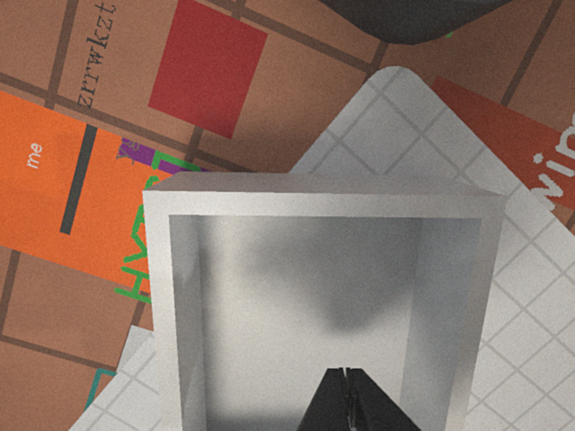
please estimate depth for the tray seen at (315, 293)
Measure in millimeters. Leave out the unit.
145
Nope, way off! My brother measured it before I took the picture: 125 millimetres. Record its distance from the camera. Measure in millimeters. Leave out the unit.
125
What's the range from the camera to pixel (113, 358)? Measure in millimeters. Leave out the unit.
131
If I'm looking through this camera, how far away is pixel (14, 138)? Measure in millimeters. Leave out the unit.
110
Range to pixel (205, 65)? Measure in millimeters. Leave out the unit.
107
